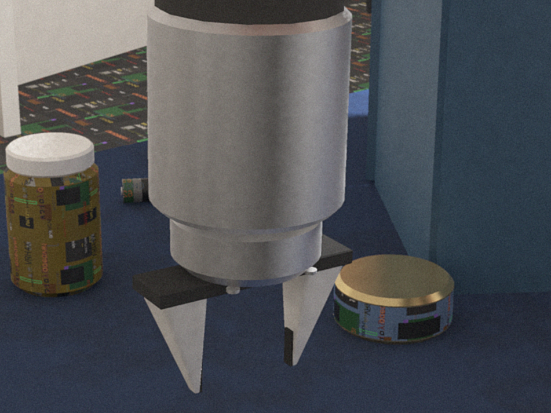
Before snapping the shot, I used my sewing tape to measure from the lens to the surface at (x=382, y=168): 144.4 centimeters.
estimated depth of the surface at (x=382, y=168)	144.4 centimeters.
